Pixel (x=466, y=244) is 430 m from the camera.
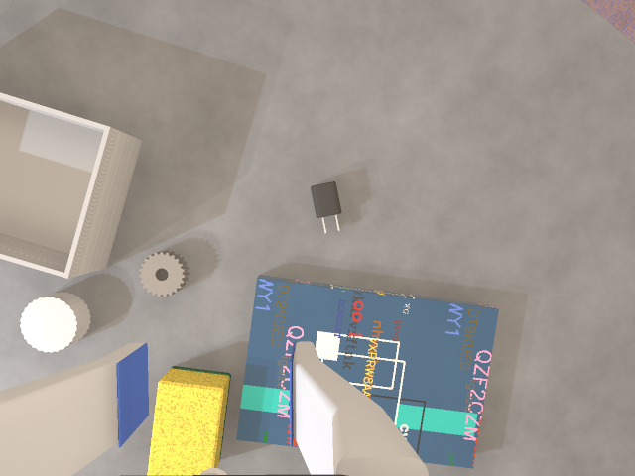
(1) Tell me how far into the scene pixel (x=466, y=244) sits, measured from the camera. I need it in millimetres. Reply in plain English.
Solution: That 430 m doesn't fit this picture. I'd estimate 428 millimetres.
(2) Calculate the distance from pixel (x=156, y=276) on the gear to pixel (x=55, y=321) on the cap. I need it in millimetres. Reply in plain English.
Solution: It's about 99 millimetres.
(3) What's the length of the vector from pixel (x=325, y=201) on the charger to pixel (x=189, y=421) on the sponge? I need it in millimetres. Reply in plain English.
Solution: I'd say 236 millimetres.
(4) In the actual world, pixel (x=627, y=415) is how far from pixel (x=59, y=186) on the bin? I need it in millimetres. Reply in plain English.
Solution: That's roughly 608 millimetres.
